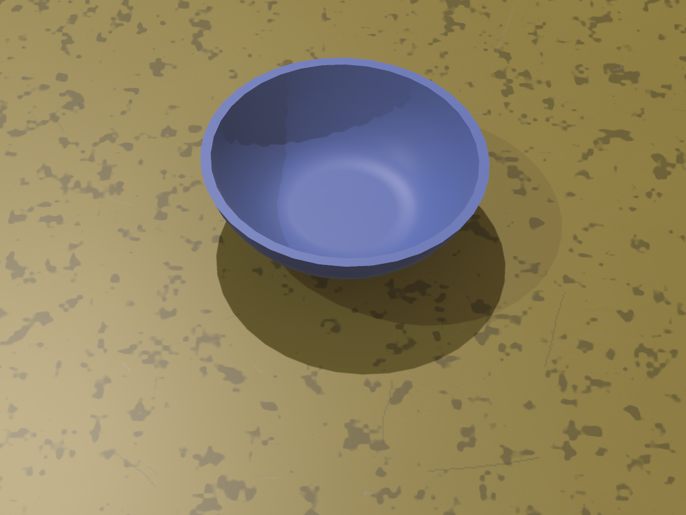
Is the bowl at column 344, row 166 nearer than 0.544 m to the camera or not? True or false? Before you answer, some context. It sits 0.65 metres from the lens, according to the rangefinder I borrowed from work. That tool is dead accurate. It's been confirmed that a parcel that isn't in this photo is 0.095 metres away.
False.

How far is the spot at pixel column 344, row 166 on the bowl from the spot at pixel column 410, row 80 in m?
0.037

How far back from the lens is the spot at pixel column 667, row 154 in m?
0.666

